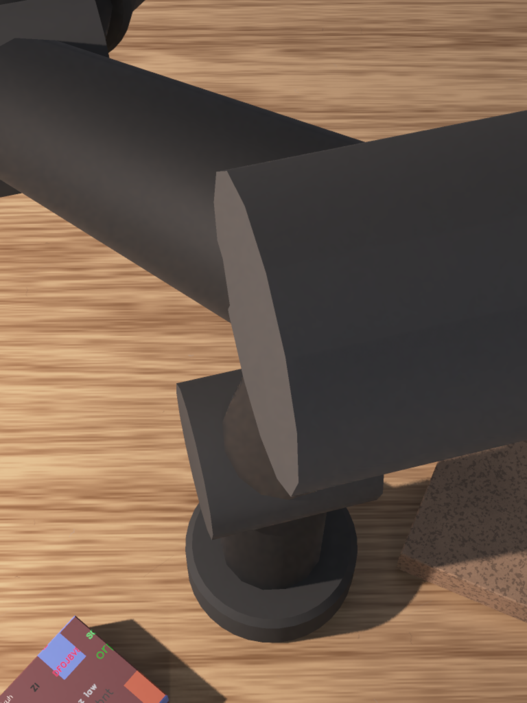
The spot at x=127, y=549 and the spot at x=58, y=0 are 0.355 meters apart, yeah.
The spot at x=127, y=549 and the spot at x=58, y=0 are 0.355 meters apart.
